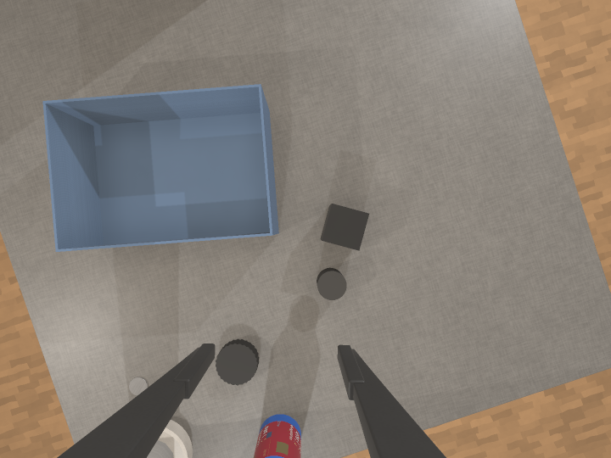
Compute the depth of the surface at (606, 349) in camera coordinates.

42.8 cm

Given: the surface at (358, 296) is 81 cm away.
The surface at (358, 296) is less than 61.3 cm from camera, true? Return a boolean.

false

